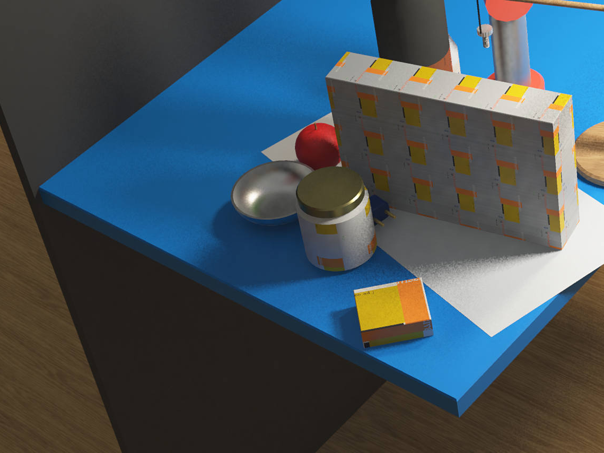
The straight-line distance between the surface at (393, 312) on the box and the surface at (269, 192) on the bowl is 0.31 m.
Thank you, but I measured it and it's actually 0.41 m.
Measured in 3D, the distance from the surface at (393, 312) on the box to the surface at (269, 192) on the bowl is 0.41 m.
